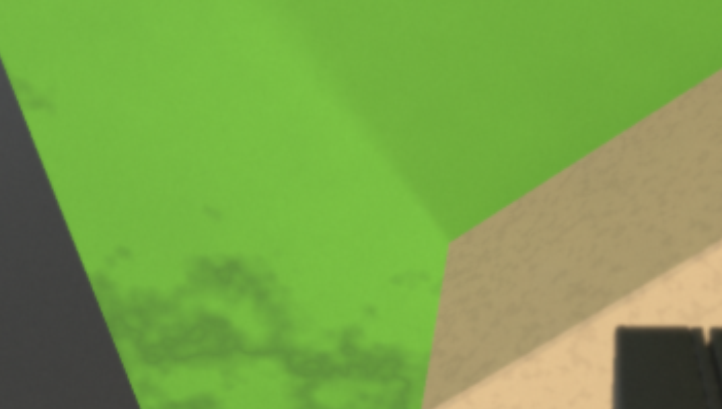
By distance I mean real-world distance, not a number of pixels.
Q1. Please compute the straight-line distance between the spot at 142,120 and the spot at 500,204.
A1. 79 millimeters

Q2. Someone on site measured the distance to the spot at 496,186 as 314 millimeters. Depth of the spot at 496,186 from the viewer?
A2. 314 millimeters

